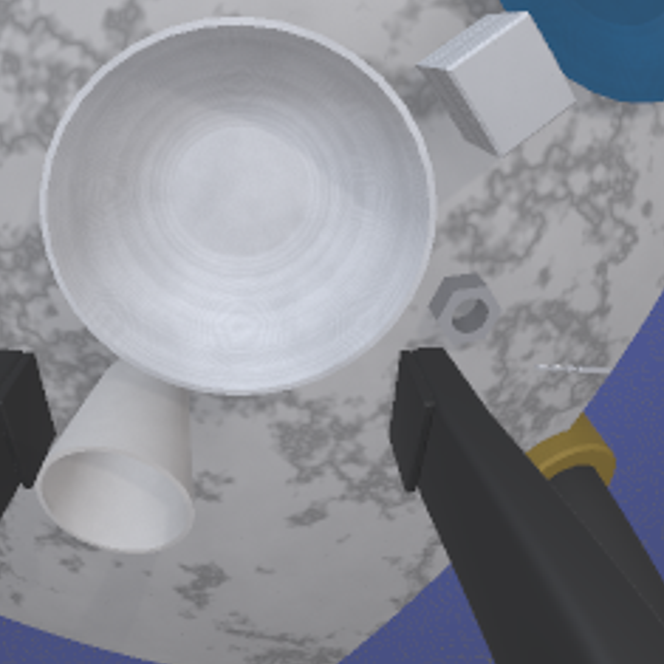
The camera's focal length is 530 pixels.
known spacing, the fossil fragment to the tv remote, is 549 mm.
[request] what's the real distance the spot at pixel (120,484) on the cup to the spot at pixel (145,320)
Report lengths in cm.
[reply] 9.9 centimetres
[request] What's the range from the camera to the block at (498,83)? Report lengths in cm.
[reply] 18.9 centimetres
